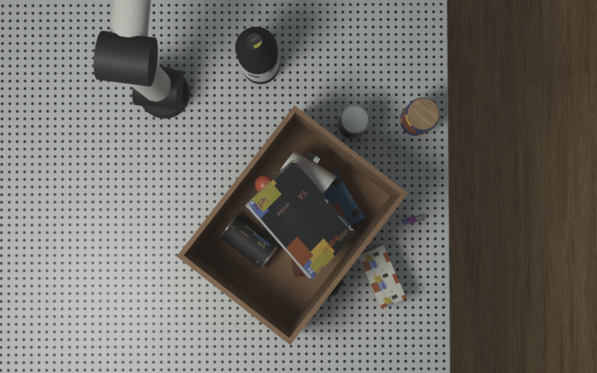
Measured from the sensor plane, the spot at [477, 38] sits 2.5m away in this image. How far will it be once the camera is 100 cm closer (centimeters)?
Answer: 150
